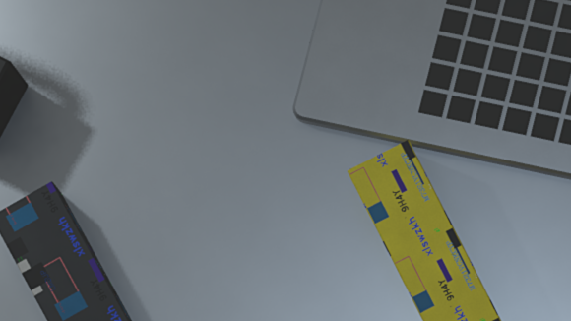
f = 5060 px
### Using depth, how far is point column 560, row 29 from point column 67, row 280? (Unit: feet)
~1.2 feet

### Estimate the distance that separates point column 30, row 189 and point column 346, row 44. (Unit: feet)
~0.8 feet

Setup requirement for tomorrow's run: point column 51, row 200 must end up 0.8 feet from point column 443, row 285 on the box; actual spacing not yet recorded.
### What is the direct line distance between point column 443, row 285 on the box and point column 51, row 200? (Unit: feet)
~0.9 feet

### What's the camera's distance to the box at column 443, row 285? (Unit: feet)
~10.7 feet

